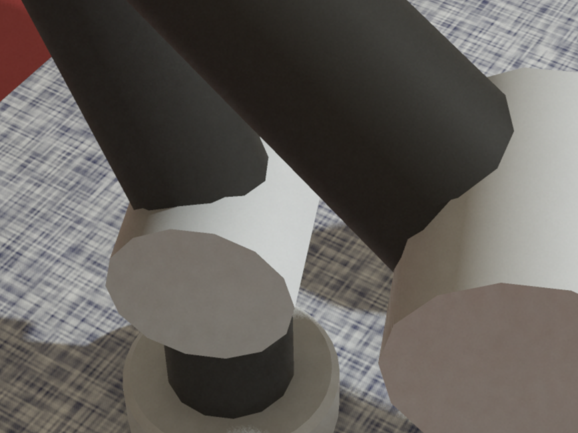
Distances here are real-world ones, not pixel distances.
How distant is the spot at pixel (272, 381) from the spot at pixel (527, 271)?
Roughly 345 mm in a straight line.
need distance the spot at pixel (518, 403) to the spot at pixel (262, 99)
~124 mm
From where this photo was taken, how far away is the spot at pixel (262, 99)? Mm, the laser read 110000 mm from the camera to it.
It looks closer to 475 mm, so I'd double-check that 110000 mm.
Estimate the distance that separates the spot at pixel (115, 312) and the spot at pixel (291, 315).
210 mm or so.
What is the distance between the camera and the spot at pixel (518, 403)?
I'd say 454 mm.
